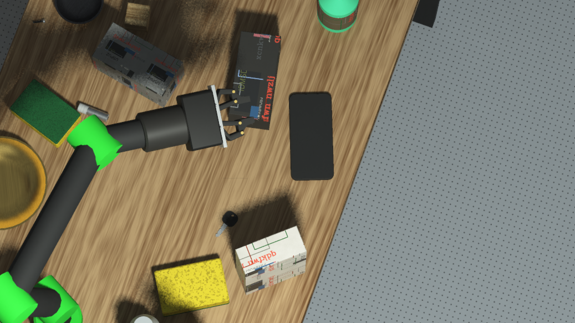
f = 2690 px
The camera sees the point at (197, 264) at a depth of 4.22 m.
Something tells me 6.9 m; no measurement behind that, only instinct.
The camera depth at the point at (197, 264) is 4.22 m.
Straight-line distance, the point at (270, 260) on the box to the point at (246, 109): 0.28 m.
